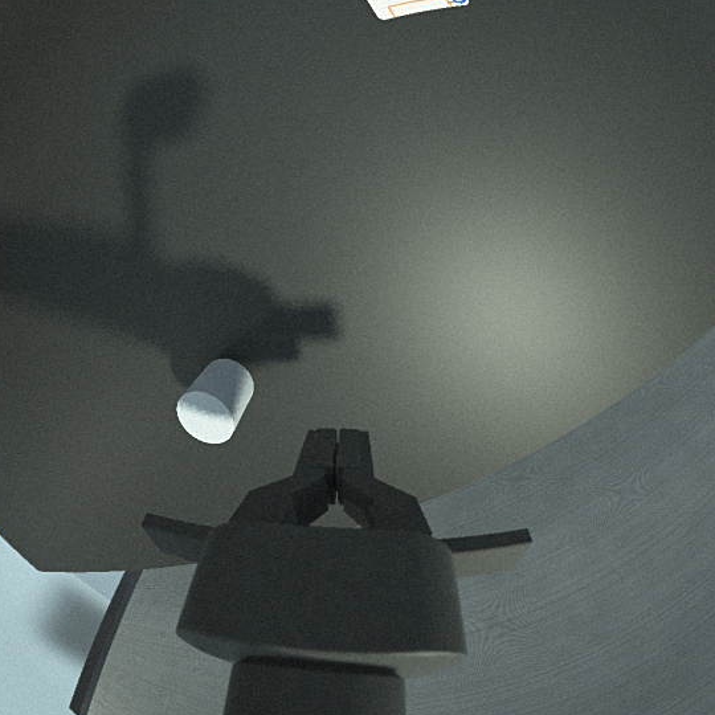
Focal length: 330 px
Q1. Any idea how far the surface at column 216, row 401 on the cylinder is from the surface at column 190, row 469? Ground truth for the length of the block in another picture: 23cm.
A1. 12cm.

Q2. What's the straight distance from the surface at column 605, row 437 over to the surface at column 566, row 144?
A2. 59.2cm.

